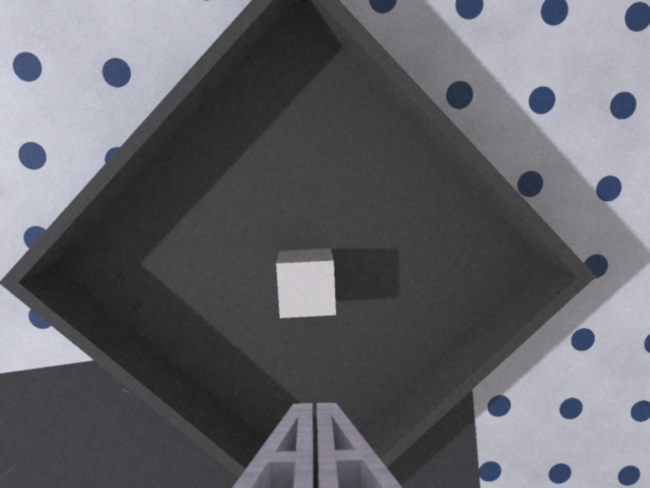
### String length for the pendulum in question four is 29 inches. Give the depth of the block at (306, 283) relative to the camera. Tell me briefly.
The depth is 9.5 inches.

